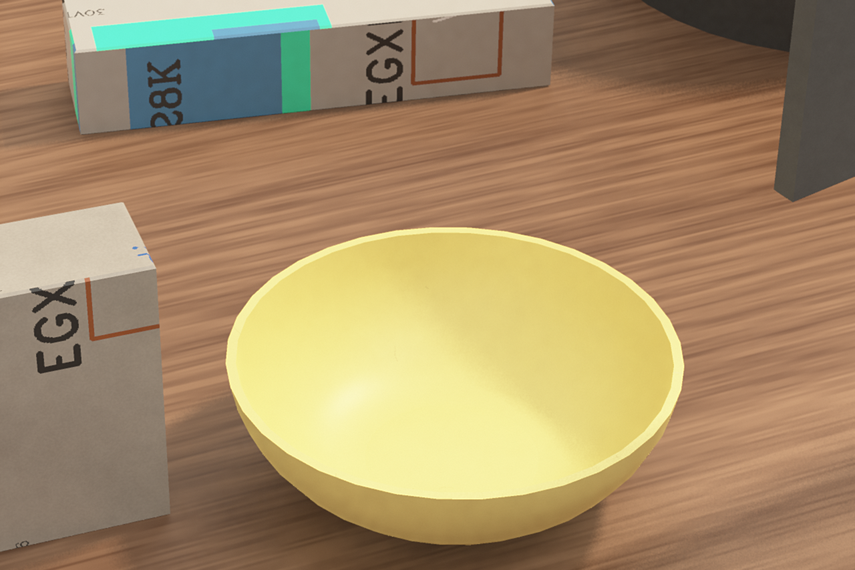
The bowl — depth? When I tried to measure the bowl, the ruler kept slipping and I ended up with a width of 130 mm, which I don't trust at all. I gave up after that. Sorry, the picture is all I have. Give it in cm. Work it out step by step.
Physical size: about 13.4 cm
Endpoints: (230, 386), (680, 386)
Apparent size = 680 - 230 = 450 px
Focal length: about 2430 px
Depth = focal length * physical size / apparent size = 2430 * 13.4 / 450 = 72.4 cm
